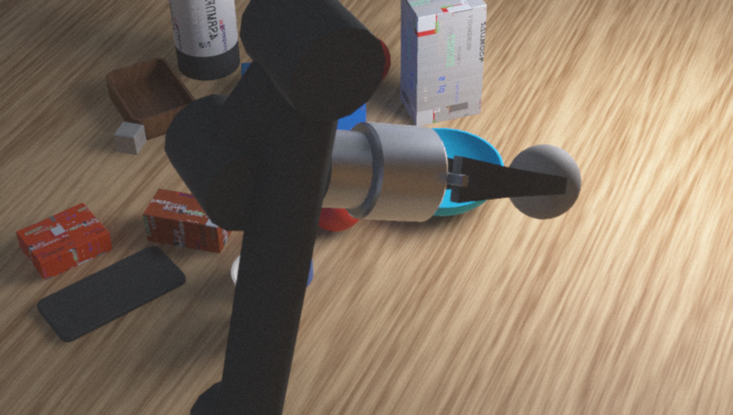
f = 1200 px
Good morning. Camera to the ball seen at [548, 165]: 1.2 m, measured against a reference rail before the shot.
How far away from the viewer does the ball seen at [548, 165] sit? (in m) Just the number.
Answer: 1.2
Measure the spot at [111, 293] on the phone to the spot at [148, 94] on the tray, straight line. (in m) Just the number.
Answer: 0.451
